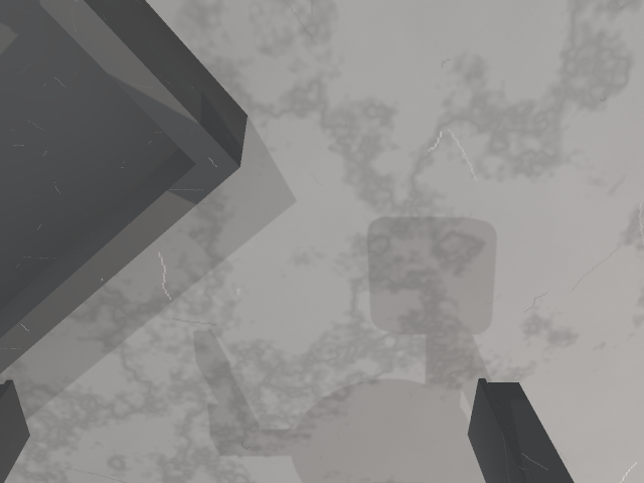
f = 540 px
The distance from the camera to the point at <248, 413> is 0.252 m.
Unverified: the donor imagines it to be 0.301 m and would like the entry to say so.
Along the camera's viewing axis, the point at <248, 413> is 0.252 m out.
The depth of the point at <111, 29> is 0.12 m.
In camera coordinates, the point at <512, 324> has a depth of 0.243 m.
